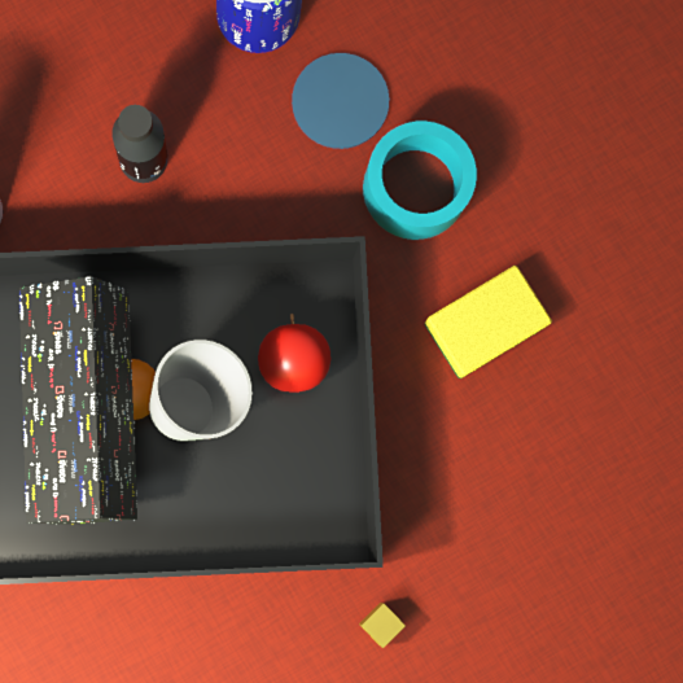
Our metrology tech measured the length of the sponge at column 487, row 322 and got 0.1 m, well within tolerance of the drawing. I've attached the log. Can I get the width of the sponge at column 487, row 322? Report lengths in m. 0.06 m
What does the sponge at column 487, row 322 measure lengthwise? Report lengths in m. 0.1 m
